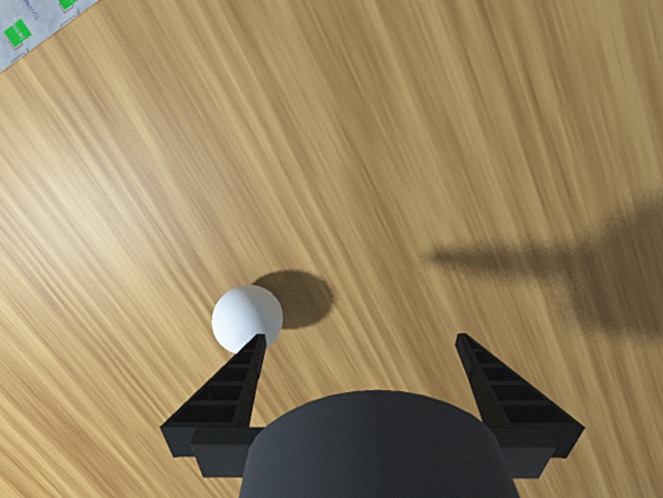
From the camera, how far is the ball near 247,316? 18cm.
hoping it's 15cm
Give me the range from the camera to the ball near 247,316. 18cm.
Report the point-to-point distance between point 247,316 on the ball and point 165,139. 11cm.
